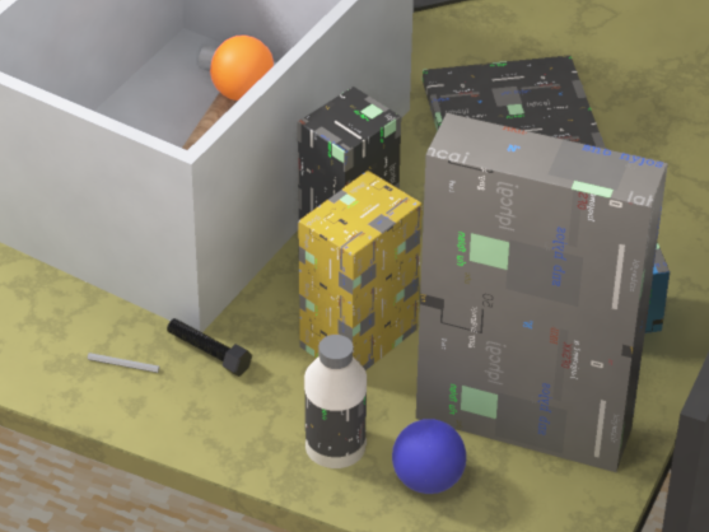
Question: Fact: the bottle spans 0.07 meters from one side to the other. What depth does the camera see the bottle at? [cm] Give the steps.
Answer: Physical size ≈ 7.0 cm (as stated)
Edge pixels: (306, 401), (365, 401)
Size in the image = 365 - 306 = 59 px
Focal length ≈ 2260 px
Depth = focal length · physical size / size in the image = 2260 · 7.0 / 59 = 268.1 cm
